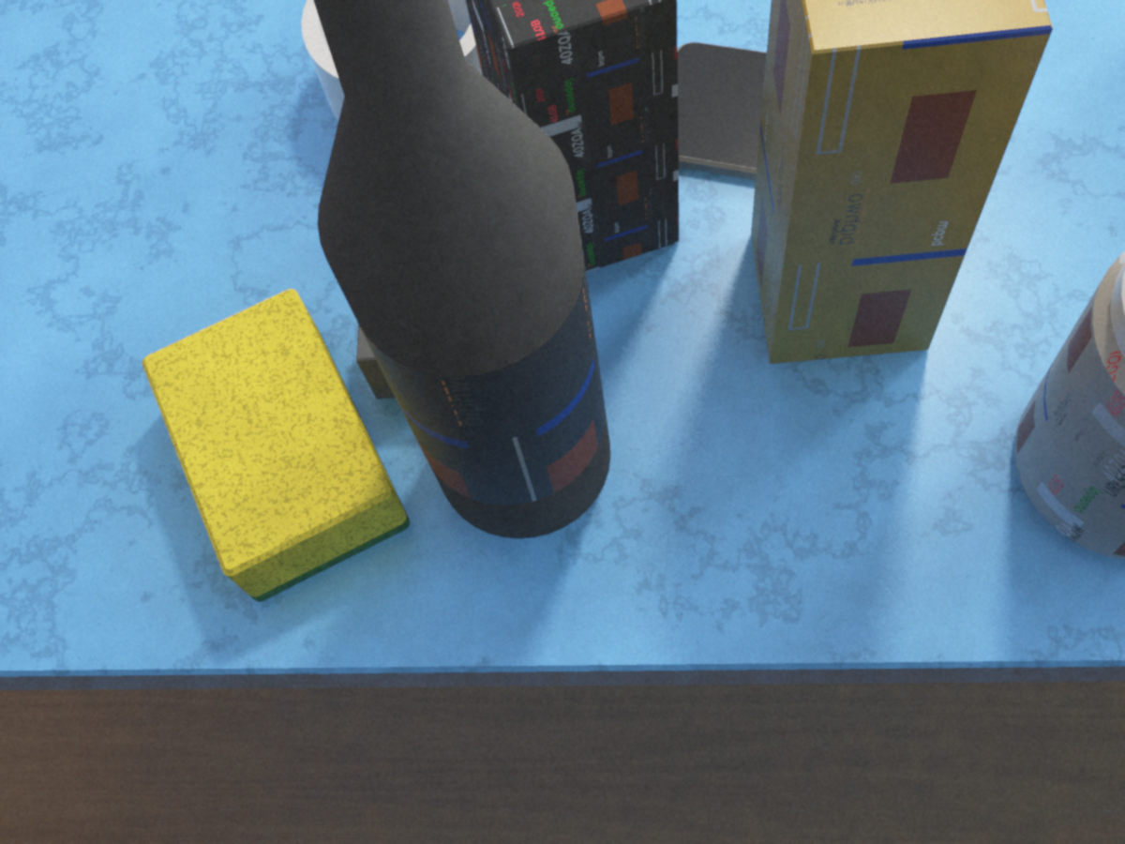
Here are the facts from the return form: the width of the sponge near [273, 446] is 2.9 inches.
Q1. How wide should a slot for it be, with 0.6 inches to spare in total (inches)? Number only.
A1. 3.5

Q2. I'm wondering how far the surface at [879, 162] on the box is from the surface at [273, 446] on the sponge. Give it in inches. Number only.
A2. 10.2

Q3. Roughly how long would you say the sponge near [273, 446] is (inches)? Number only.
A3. 4.6

